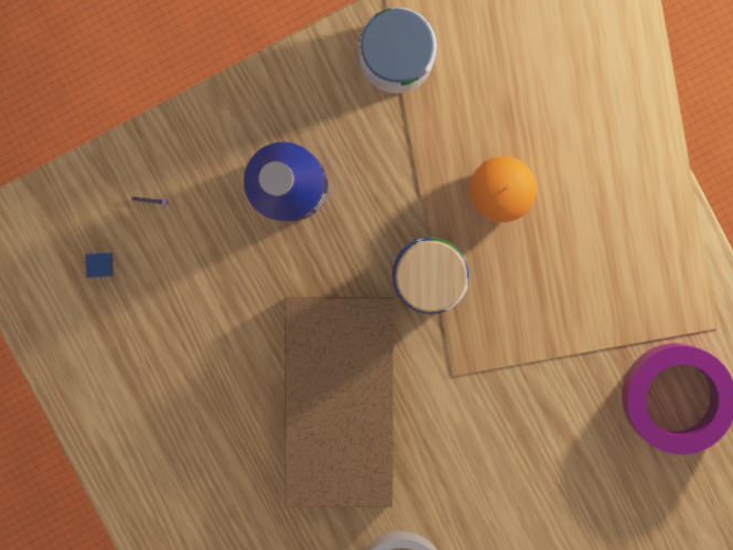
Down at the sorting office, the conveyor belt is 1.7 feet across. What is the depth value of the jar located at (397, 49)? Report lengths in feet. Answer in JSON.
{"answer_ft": 5.7}
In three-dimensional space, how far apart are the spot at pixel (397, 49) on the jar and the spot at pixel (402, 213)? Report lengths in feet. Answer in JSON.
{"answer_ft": 0.7}
